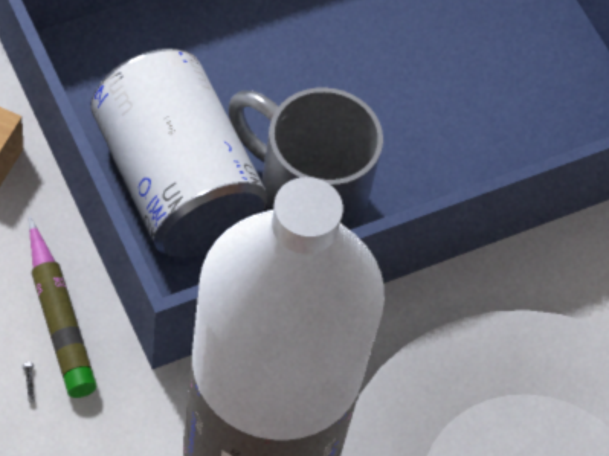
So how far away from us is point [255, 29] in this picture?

1244mm

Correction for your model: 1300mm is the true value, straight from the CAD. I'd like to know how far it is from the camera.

1300mm

